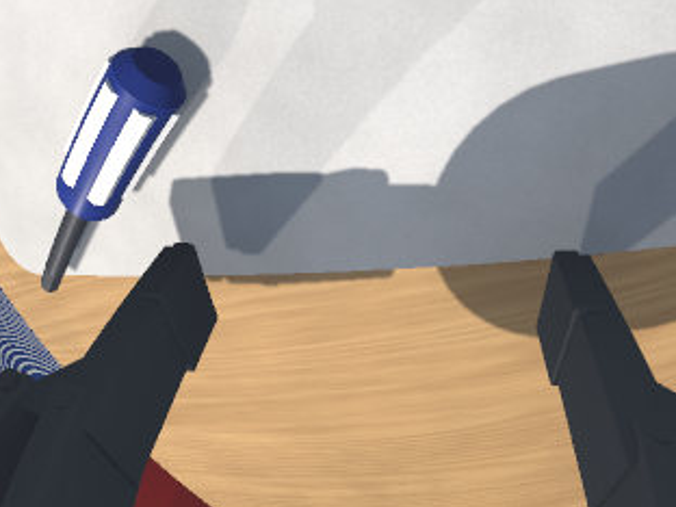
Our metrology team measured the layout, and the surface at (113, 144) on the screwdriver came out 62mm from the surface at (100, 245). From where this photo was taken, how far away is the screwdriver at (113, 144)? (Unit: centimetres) 9.4
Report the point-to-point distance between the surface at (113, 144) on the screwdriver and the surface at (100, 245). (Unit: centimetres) 6.2
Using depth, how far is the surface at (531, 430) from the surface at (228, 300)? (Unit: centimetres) 13.1
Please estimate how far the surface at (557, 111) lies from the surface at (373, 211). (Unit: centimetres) 5.2
